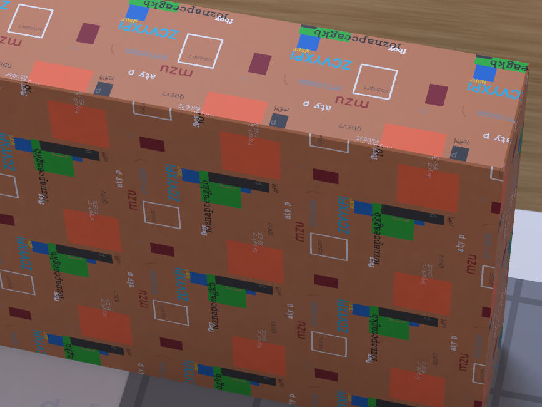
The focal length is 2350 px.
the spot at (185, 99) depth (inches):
36.1
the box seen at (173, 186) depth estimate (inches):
37.6
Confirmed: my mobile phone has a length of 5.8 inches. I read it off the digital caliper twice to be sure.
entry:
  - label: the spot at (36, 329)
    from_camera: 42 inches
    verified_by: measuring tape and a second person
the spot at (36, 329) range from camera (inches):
42
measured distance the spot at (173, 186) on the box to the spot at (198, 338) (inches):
4.2
